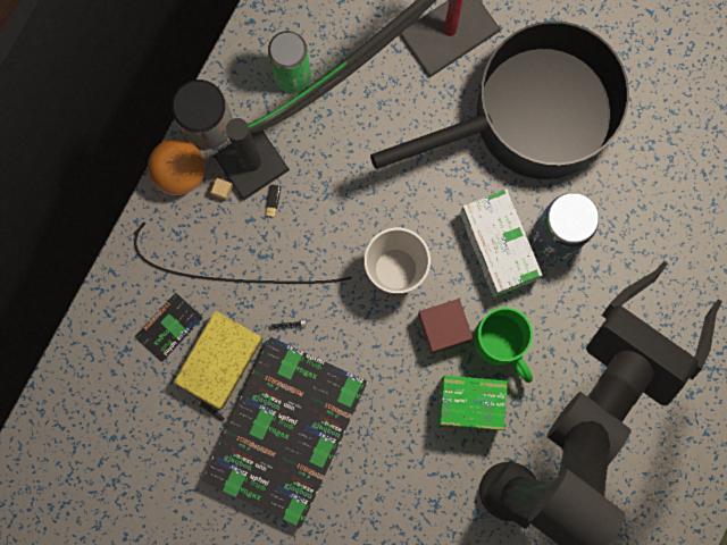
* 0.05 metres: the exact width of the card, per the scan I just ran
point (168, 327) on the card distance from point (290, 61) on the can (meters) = 0.4
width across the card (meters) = 0.05
